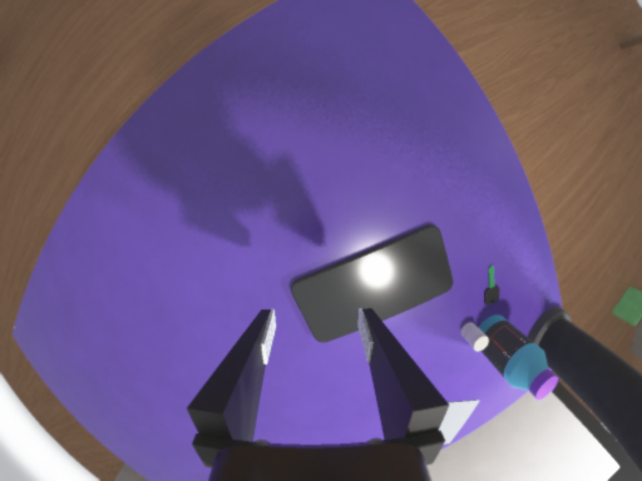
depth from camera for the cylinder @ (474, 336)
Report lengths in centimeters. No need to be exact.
25
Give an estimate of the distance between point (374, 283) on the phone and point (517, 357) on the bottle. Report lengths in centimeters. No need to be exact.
17
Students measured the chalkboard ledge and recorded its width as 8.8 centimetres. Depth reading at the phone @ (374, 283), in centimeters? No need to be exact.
25
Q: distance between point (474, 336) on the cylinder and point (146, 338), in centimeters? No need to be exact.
39
